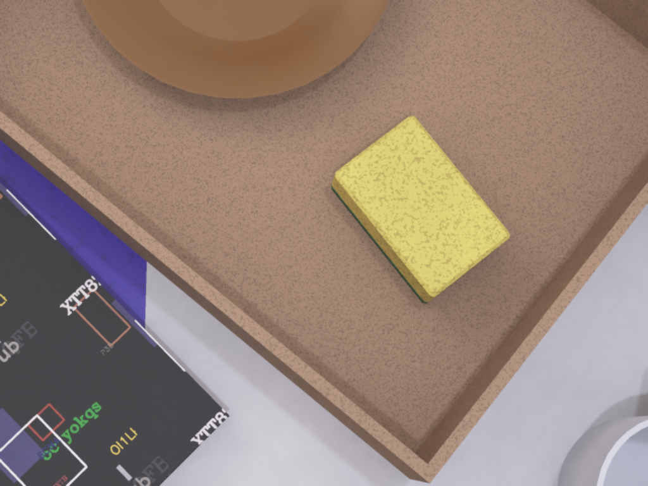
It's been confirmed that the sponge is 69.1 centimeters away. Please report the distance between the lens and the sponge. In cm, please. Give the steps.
Distance from the camera ≈ 69.1 cm (from the question)
There's nothing to calculate: the depth is 69.1 cm.
